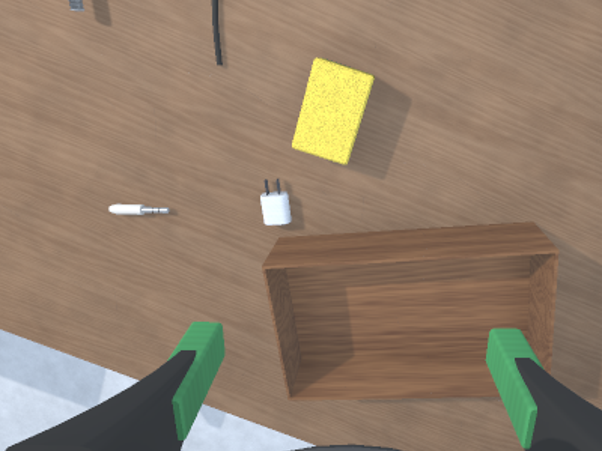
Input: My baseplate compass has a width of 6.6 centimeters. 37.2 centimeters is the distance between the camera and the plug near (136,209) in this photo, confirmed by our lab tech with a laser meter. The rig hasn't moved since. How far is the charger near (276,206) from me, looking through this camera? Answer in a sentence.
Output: The z-distance from the camera to the charger near (276,206) is 33.9 centimeters.
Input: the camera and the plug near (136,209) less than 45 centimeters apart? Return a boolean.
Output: true
